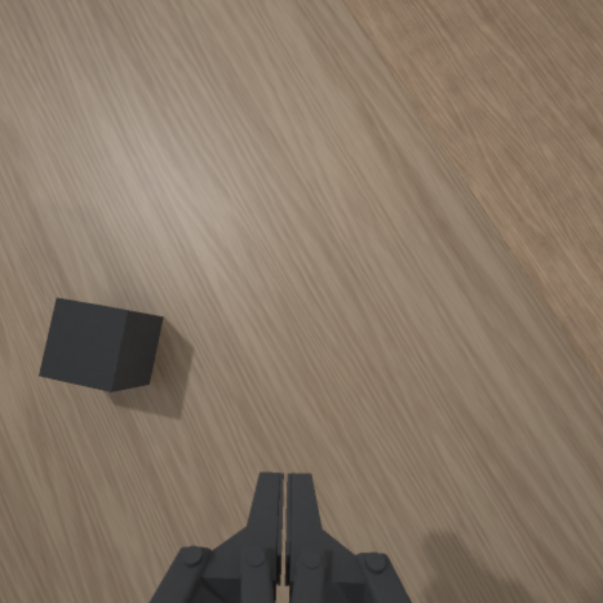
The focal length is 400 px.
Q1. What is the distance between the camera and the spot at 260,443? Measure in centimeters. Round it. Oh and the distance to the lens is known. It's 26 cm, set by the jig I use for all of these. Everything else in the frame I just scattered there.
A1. 26

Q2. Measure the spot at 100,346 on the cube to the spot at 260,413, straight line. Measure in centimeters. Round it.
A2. 11

